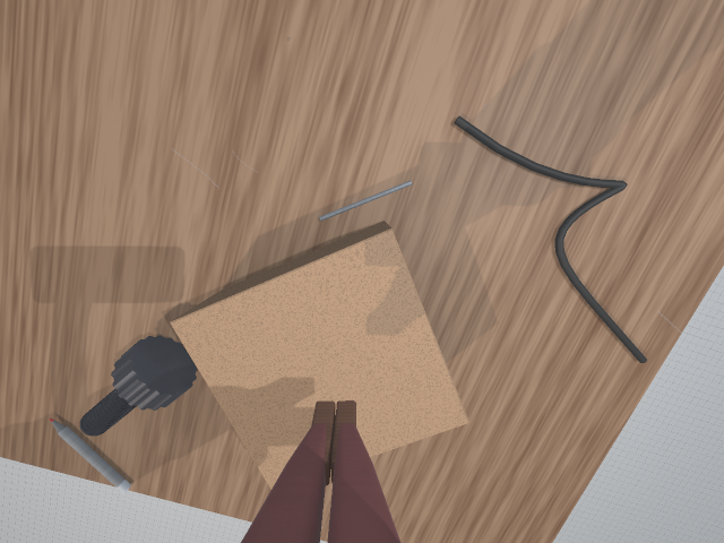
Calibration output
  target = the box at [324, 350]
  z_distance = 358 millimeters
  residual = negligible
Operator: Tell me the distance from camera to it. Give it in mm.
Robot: 358 mm
